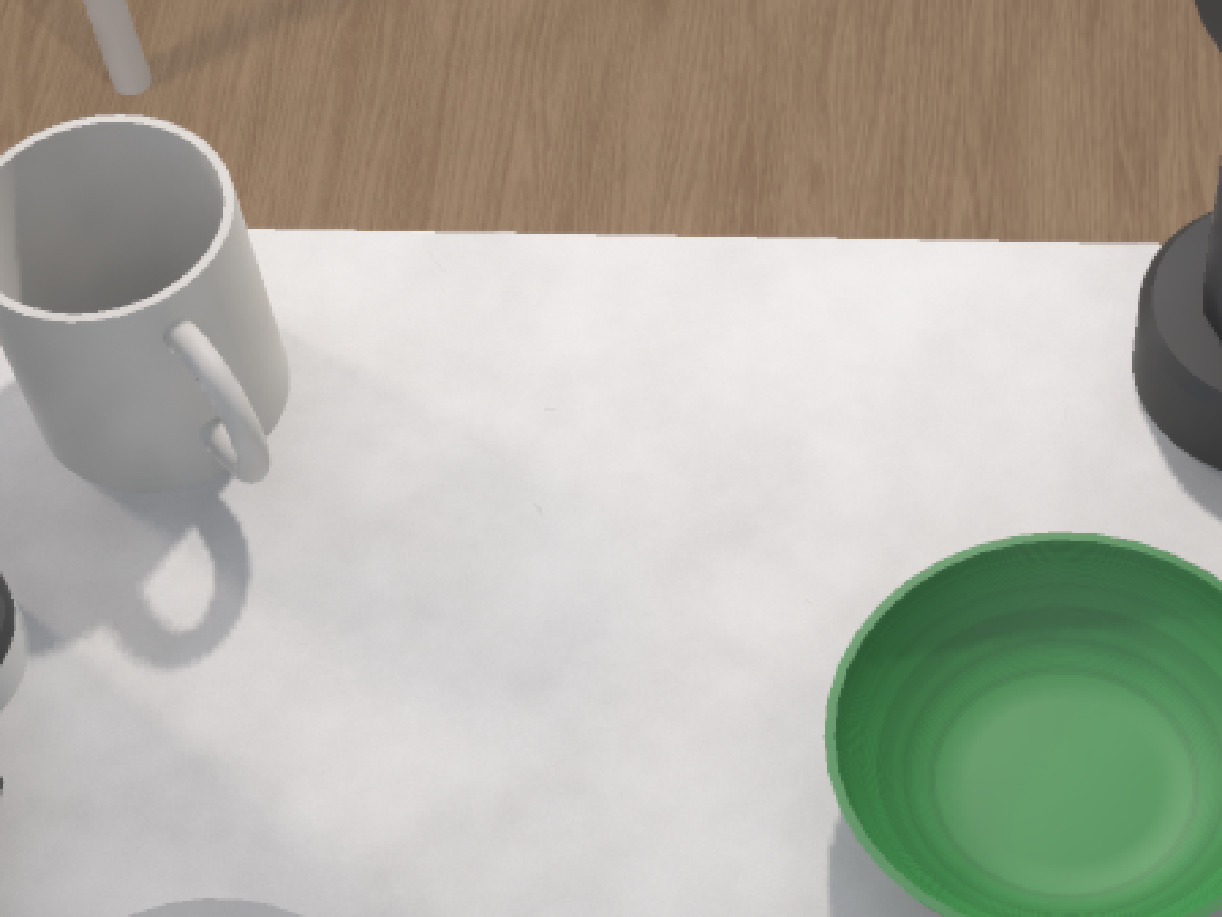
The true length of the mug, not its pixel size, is 4 inches.
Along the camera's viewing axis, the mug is 33 inches out.
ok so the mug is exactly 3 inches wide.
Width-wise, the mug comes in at 3 inches.
